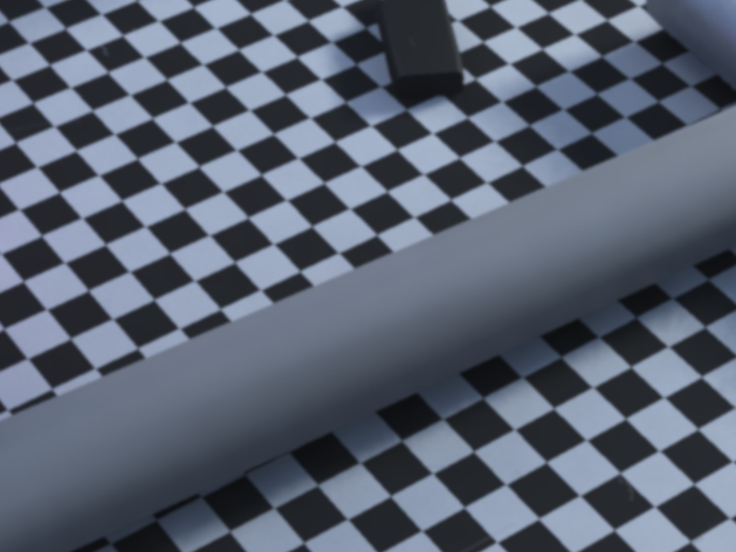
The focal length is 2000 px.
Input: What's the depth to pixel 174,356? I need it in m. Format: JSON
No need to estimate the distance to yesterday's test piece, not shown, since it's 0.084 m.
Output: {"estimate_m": 0.334}
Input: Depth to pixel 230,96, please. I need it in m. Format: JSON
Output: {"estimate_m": 0.421}
